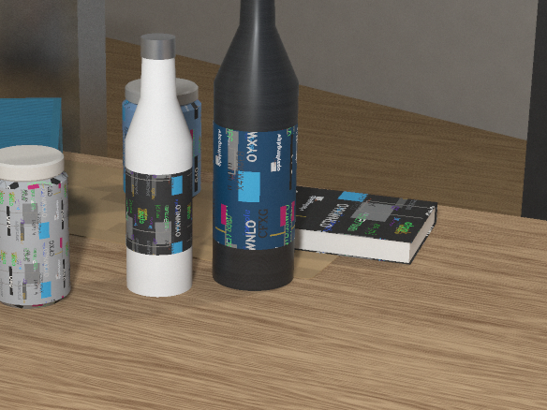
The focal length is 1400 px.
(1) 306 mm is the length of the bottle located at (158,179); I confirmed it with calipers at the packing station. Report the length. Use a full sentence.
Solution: The true length of the bottle located at (158,179), not its pixel size, is 306 mm.
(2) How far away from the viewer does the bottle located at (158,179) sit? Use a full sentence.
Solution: The bottle located at (158,179) is at a depth of 1586 mm.
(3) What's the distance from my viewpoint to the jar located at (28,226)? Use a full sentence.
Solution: The depth of the jar located at (28,226) is 1551 mm.
